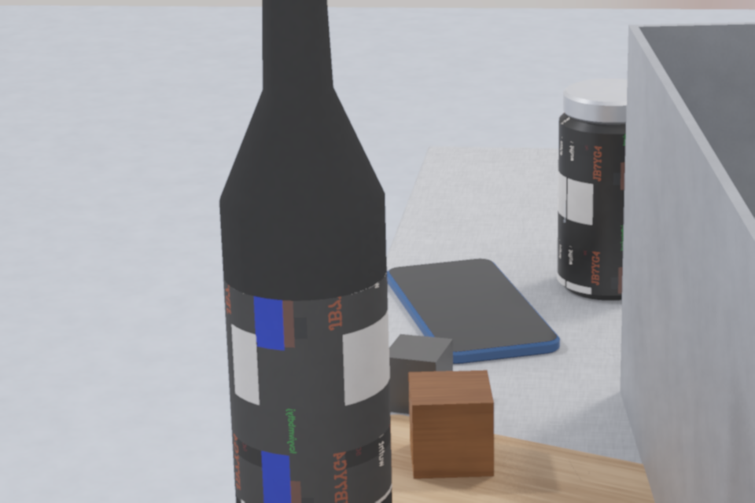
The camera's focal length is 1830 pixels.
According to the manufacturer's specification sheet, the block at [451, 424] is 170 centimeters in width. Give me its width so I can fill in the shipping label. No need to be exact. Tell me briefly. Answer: 170 centimeters can't be right. It looks like about 4 centimeters.
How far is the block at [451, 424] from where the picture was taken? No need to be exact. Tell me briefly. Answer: Its depth is about 97 centimeters.
